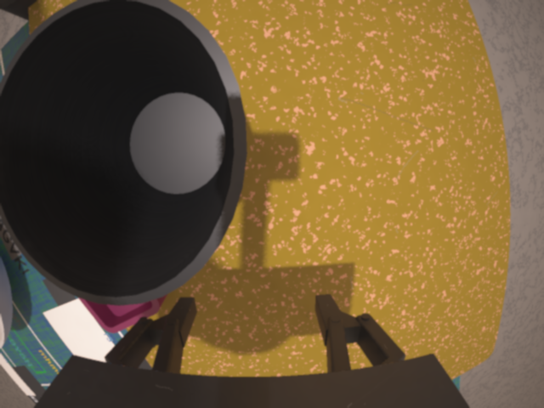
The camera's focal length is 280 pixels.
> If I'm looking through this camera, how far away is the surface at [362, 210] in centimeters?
16.6
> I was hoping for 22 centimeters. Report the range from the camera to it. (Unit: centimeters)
16.6
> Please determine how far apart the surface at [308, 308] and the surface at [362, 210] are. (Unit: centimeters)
7.6
